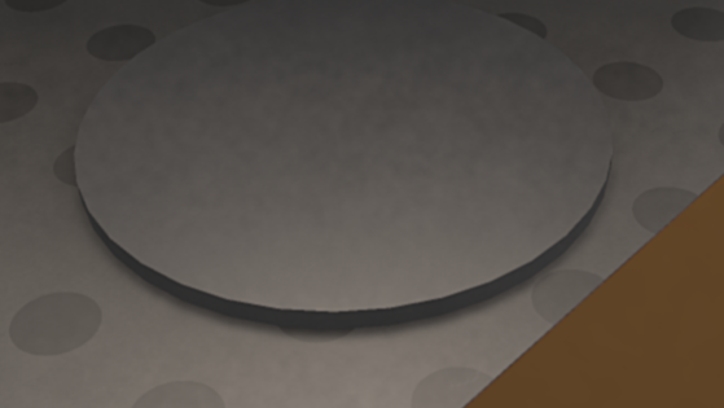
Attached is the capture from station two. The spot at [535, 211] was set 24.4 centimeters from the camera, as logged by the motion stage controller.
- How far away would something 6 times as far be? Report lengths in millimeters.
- 1464 mm
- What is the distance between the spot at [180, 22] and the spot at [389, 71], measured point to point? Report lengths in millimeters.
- 60 mm
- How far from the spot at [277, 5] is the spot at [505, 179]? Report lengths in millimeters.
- 87 mm
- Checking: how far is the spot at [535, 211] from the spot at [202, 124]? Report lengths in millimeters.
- 76 mm
